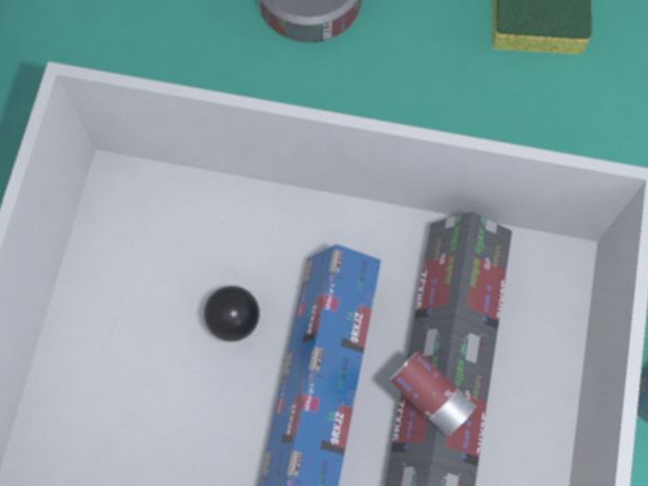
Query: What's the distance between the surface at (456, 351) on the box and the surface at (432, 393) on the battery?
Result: ~4.8 centimetres
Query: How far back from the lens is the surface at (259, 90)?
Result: ~77.5 centimetres
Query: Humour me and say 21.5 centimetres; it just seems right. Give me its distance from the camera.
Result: ~77.5 centimetres
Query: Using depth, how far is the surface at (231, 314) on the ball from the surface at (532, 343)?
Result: ~21.6 centimetres
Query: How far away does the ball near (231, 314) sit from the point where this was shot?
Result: ~67.2 centimetres
